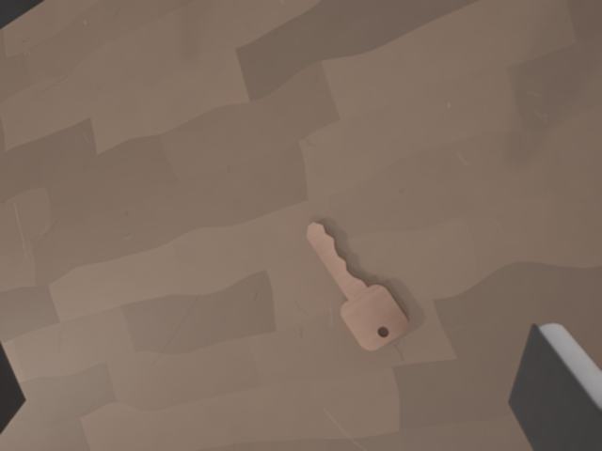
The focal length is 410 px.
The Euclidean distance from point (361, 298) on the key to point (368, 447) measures 5.7 centimetres.
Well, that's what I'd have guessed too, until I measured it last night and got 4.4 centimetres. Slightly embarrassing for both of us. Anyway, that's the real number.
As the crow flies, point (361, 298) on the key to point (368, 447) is 4.4 centimetres.
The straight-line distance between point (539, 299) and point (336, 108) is 7.3 centimetres.
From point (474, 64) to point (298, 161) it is 5.3 centimetres.
